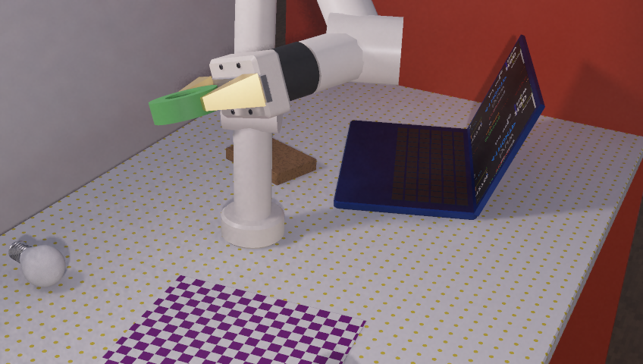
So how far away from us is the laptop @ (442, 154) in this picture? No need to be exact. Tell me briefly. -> Looks like 147 cm.
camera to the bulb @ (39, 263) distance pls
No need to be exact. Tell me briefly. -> About 109 cm.
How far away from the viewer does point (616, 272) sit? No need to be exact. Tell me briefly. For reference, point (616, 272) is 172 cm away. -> The answer is 172 cm.
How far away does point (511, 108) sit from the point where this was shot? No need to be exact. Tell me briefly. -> Depth: 134 cm.
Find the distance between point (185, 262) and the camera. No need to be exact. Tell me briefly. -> The depth is 118 cm.
